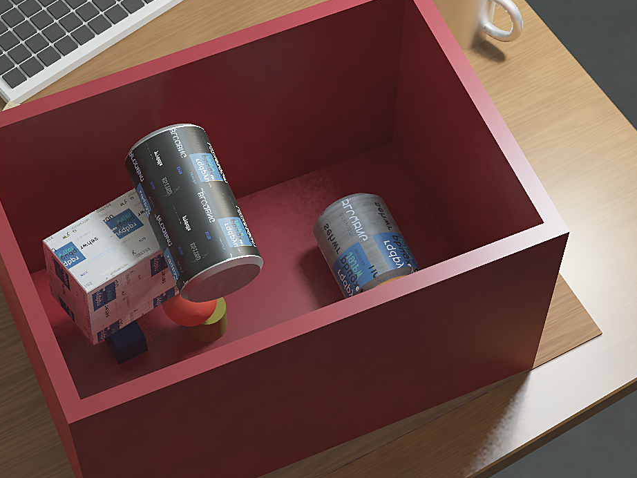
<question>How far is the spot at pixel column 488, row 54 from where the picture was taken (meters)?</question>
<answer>Depth: 1.58 metres.</answer>
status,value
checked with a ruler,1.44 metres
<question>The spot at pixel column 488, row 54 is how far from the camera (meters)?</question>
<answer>That's given as 1.44 metres.</answer>
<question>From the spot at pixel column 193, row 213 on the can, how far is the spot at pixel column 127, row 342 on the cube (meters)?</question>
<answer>I get 0.17 metres.</answer>
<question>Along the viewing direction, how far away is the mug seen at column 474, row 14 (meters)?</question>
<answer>Depth: 1.4 metres.</answer>
